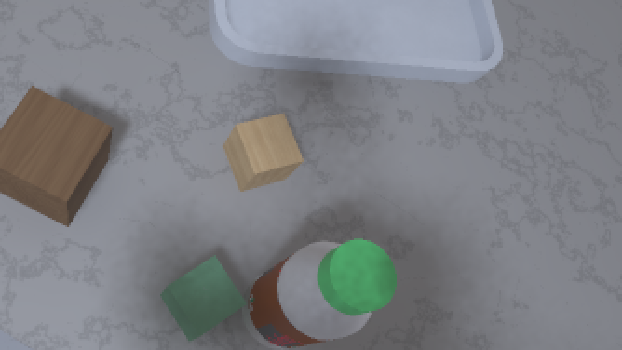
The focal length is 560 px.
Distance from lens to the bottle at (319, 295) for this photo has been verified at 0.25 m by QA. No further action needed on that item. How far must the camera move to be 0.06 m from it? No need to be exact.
0.19 m
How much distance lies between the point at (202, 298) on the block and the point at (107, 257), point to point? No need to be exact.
approximately 0.06 m
